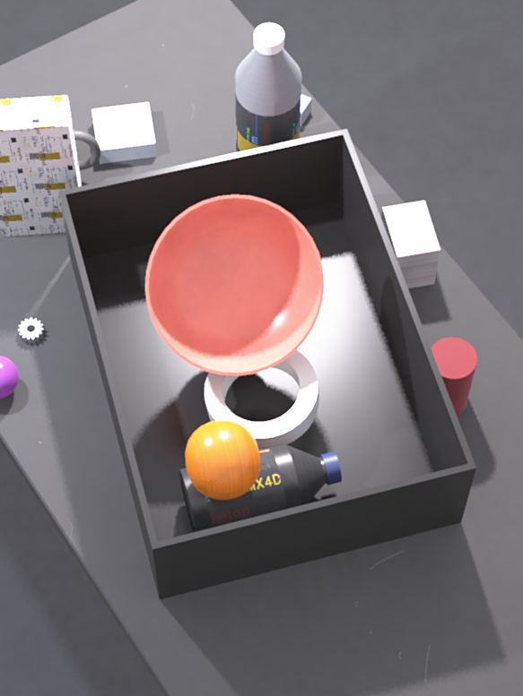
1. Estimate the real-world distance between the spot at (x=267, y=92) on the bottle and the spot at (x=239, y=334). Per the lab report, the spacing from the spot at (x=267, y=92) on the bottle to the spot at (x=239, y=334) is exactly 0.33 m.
0.33 m
